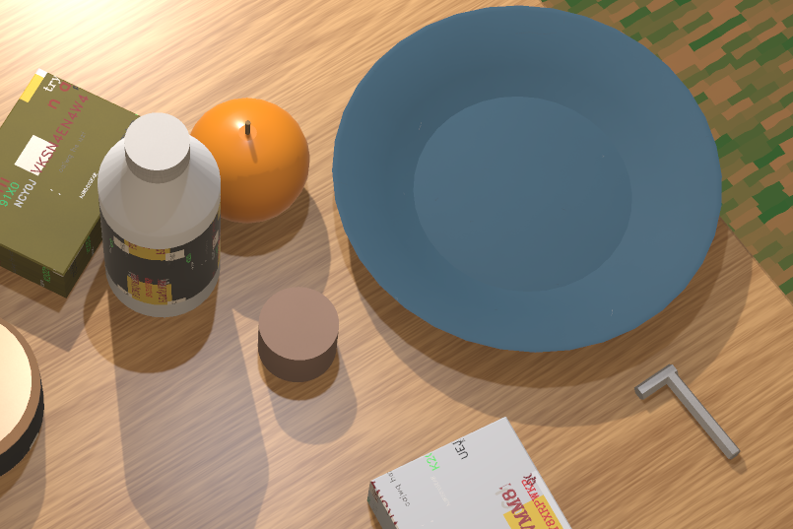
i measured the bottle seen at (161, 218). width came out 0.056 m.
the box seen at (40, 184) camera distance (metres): 1.226
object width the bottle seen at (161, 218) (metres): 0.056
